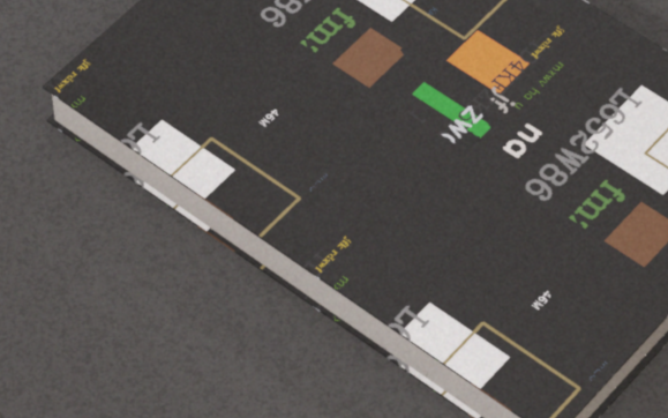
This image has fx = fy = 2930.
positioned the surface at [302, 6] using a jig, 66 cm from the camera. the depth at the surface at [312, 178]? That's 63.2 cm.
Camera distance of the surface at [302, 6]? 66 cm, as you mentioned.
